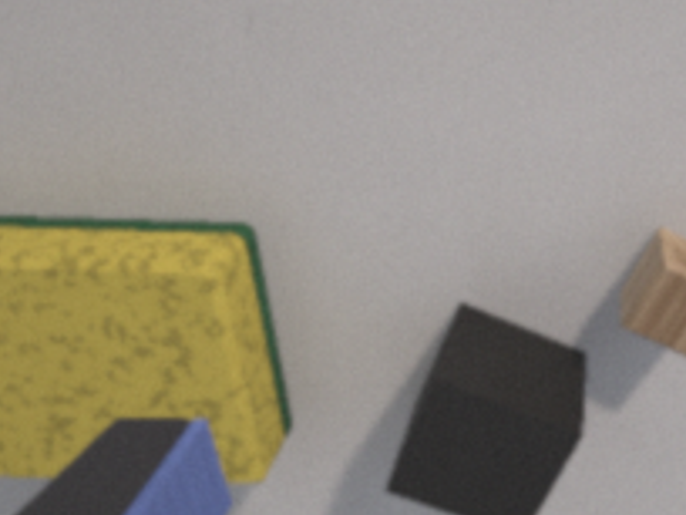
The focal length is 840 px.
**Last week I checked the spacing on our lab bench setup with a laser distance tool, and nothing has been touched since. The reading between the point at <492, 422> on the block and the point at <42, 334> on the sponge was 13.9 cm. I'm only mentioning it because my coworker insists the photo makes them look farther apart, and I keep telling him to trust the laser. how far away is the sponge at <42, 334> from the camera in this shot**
It's 29.2 cm away.

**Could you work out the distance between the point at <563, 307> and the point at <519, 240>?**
I get 2.8 cm.

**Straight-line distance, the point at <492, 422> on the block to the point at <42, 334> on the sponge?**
Straight line: 13.9 cm.

